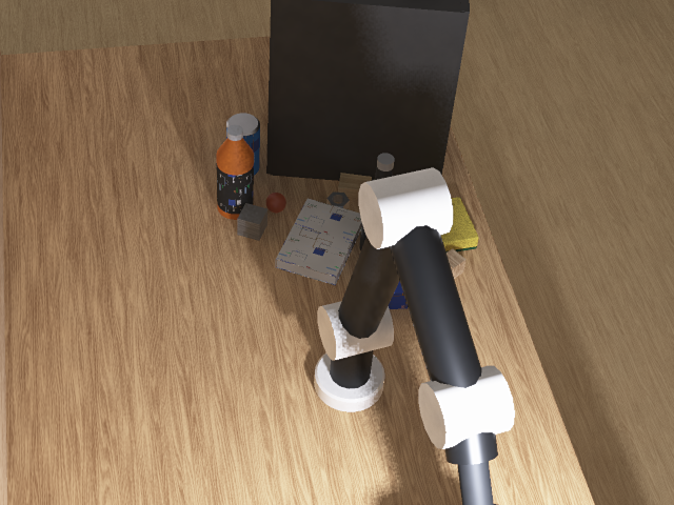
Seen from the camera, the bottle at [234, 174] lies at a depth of 2.27 m.
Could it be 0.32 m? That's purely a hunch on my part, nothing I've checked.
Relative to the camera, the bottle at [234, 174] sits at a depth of 2.27 m.
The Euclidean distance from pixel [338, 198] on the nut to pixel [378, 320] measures 0.54 m.
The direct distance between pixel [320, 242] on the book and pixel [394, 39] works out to 0.4 m.
